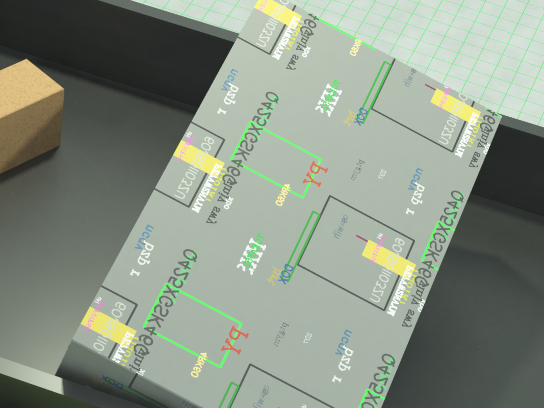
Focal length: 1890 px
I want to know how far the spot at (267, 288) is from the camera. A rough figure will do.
120 cm

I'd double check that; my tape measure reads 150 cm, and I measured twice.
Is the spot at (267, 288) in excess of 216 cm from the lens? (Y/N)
N

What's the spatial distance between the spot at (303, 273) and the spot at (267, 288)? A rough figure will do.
4 cm

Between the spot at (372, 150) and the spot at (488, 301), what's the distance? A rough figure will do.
20 cm

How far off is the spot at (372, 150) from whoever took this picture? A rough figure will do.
160 cm

